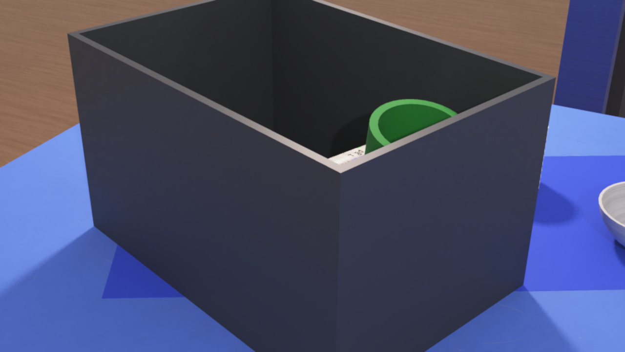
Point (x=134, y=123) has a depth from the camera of 77.3 cm.
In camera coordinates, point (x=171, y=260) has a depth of 80.8 cm.
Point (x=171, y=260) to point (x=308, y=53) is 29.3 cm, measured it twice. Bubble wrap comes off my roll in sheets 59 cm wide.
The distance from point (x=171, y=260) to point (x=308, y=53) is 29.3 cm.
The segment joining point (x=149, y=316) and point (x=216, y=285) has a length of 7.9 cm.
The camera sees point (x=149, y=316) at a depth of 78.6 cm.
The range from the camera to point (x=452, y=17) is 404.5 cm.
